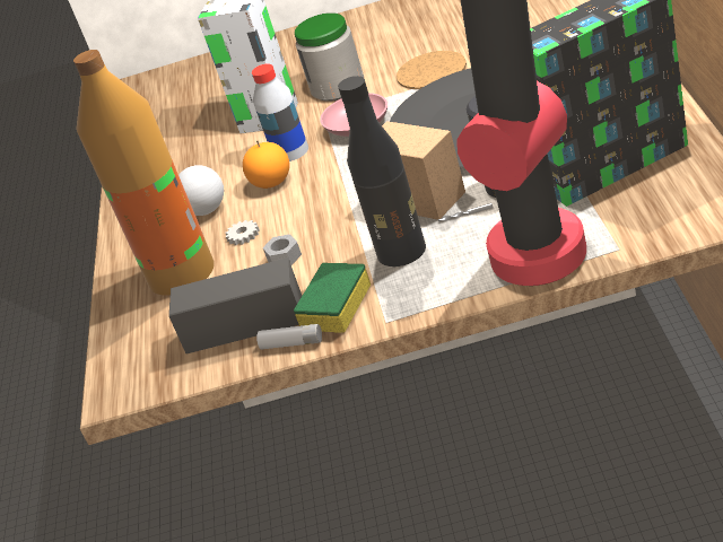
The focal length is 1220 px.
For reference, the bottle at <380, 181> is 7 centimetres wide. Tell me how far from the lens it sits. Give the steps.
Real size = 7.0 cm (as stated)
Opposite edges: (353, 178), (402, 163)
Size in the image = √((402 − 353)² + (178 − 163)²) = 51 px
Depth = focal length × real size ÷ size in the image = 1220 × 7.0 ÷ 51 = 167.5 cm
